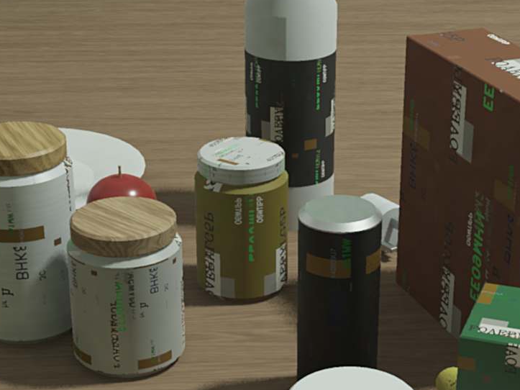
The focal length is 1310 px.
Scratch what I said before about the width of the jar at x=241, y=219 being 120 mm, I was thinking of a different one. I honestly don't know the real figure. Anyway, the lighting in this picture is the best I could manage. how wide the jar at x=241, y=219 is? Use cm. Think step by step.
Distance from the camera ~ 98.1 cm
Edge pixels: (195, 219), (287, 219)
Apparent span = 287 - 195 = 92 px
Actual span = distance from the camera * apparent span / focal length = 98.1 * 92 / 1310 = 6.9 cm
